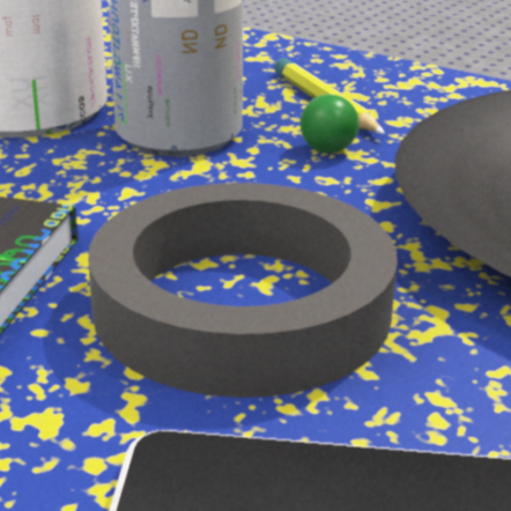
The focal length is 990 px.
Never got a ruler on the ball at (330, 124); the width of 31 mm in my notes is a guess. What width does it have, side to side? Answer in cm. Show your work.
Depth: about 46.3 cm
Opposite edges: (308, 144), (350, 103)
Size in the image = sqrt((350 - 308)^2 + (144 - 103)^2) = 59 px
Real size = depth * size in the image / focal length = 46.3 * 59 / 990 = 2.8 cm
